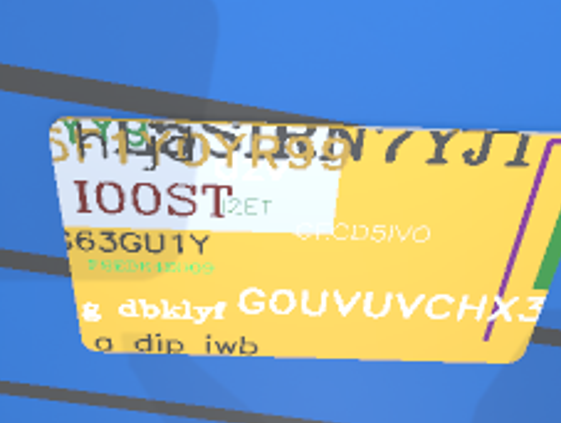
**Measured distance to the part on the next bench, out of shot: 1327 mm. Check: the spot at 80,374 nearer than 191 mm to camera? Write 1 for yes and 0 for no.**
1

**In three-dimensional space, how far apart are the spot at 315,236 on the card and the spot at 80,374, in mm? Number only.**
60

